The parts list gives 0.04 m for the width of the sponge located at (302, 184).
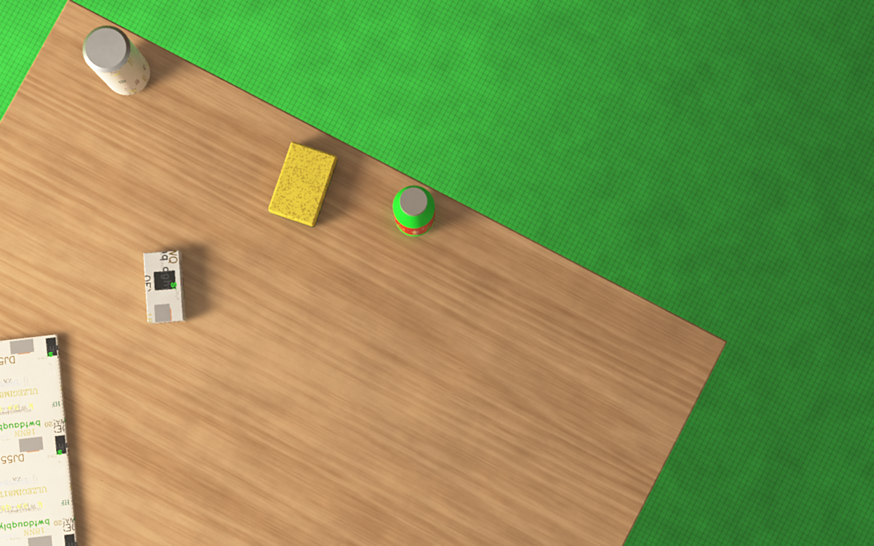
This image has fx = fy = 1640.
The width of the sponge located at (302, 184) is 0.04 m.
